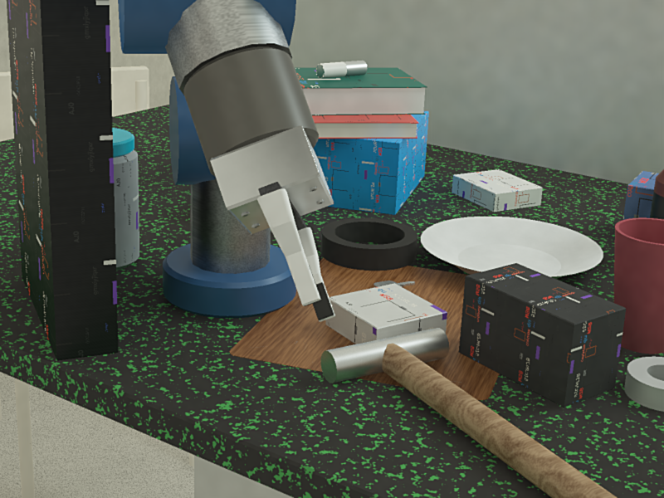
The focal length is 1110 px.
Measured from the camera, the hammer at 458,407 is 82.1 cm away.
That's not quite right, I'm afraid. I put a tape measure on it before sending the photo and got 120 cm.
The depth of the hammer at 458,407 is 120 cm.
